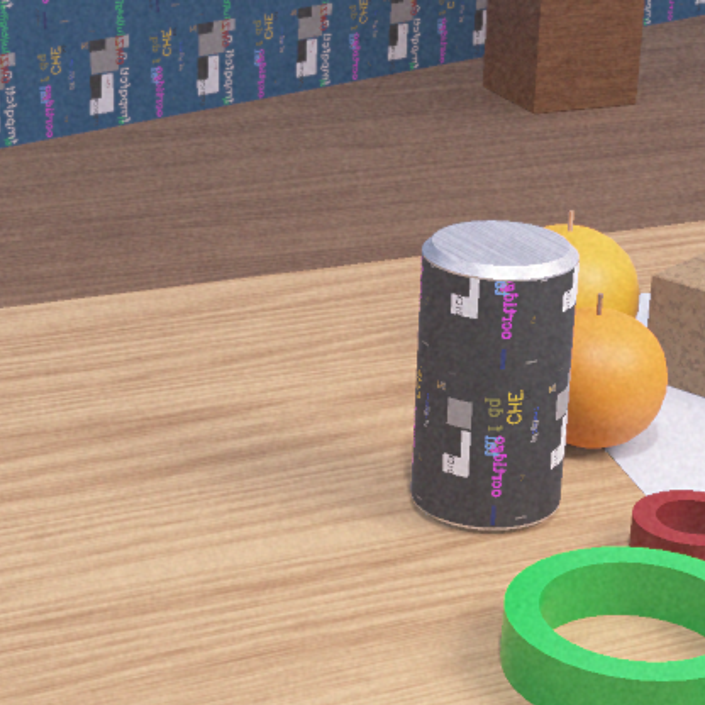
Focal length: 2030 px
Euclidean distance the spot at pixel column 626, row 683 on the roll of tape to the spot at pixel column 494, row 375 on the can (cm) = 16.6
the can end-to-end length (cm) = 13.4
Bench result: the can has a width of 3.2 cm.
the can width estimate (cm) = 3.2
